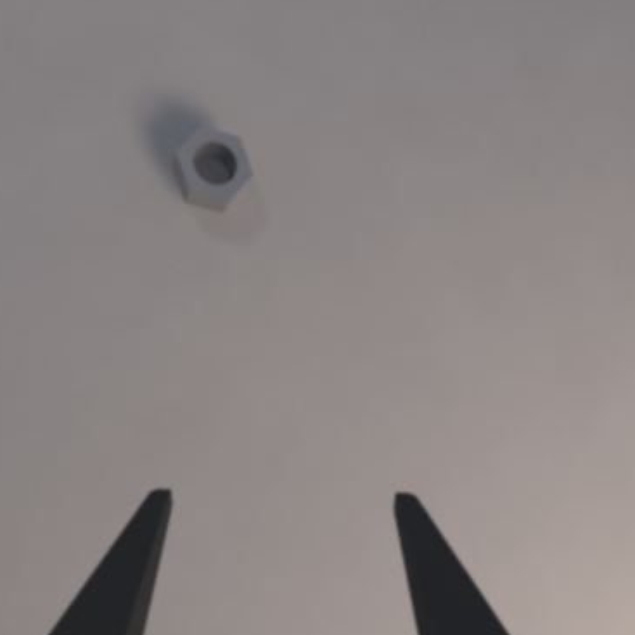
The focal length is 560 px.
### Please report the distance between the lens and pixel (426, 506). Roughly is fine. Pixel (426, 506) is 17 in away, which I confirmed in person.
17 in

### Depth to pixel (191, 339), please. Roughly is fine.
about 15 in

